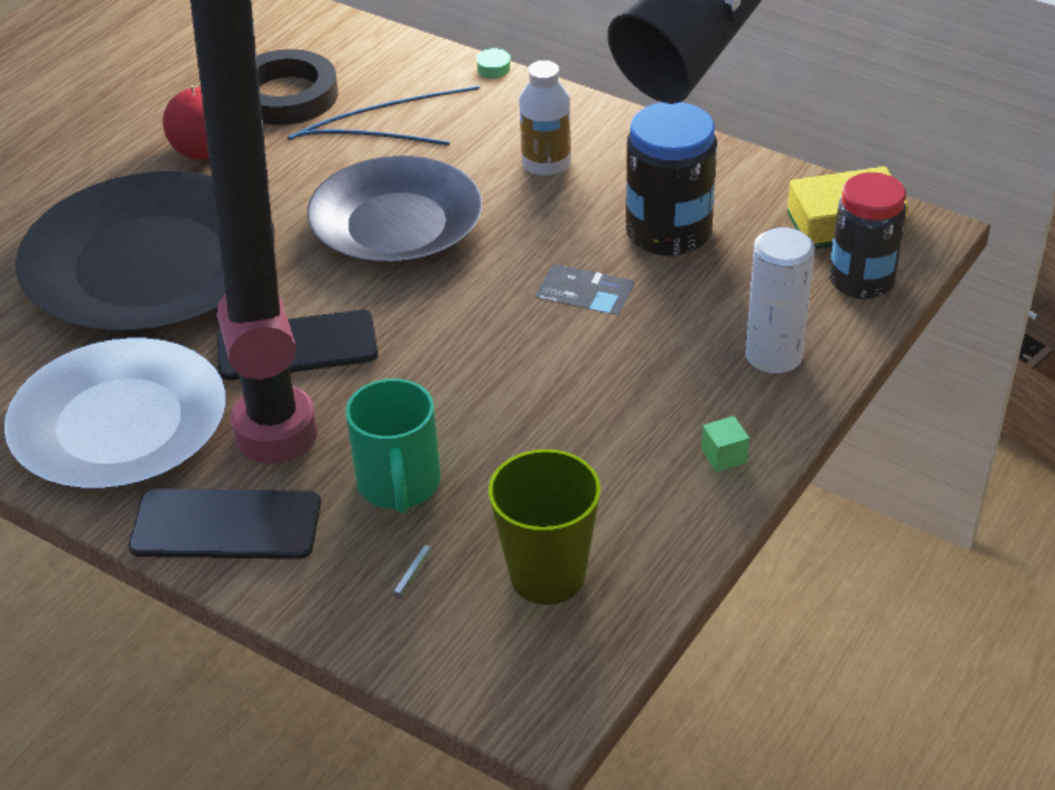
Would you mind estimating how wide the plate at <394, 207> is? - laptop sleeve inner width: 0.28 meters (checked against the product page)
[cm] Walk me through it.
Distance from the camera ≈ 171.3 cm
Opposite edges: (307, 208), (480, 208)
Size in pixels = 480 - 307 = 173 px
Focal length ≈ 1690 px
Real size = distance from the camera * size in pixels / focal length = 171.3 * 173 / 1690 = 17.5 cm
